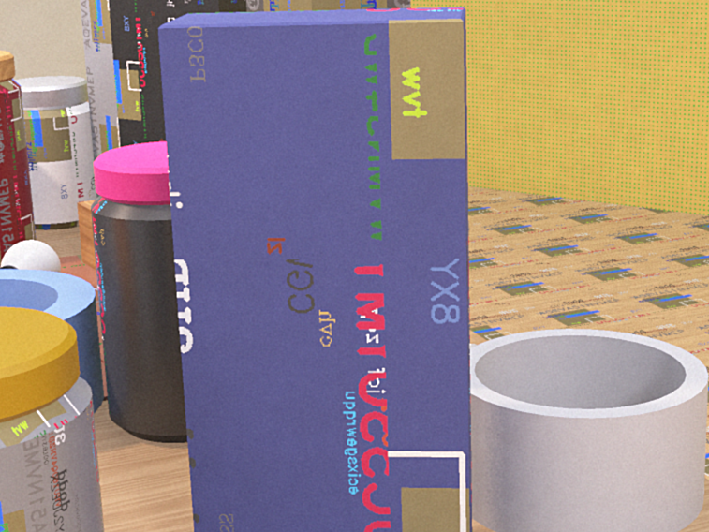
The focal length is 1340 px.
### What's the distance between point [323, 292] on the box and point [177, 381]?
My estimate is 150 millimetres.

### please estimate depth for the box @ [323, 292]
Approximately 410 millimetres.

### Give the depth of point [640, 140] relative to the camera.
Its depth is about 3966 millimetres.

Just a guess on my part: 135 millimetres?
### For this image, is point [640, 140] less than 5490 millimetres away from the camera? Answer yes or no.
Yes

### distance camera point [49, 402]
Roughly 366 millimetres from the viewpoint.

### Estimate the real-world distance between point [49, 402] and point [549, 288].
roughly 2944 millimetres

